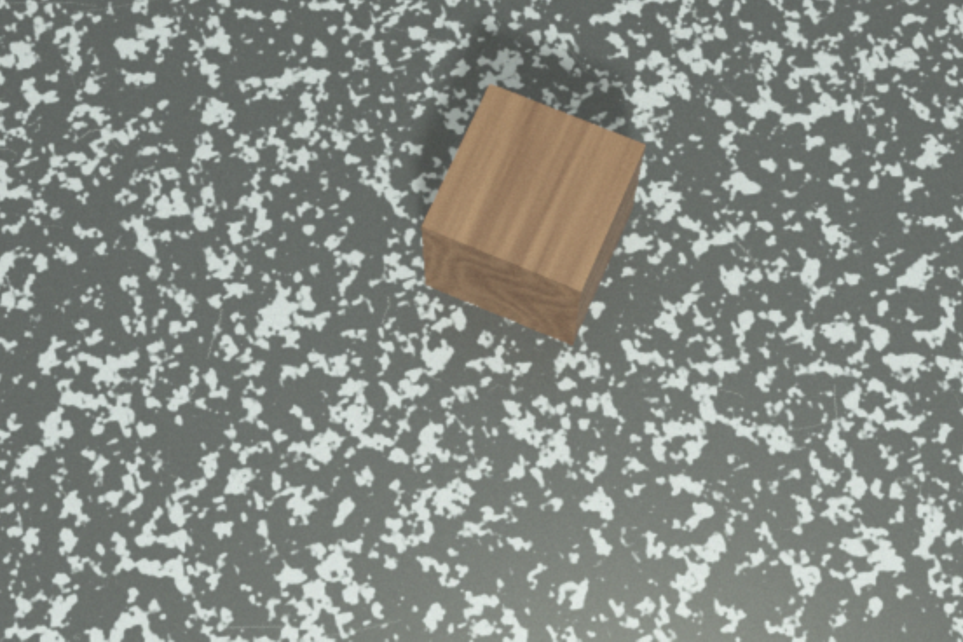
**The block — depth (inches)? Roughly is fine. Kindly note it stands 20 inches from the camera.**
20 inches

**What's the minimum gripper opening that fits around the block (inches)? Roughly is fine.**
2 inches

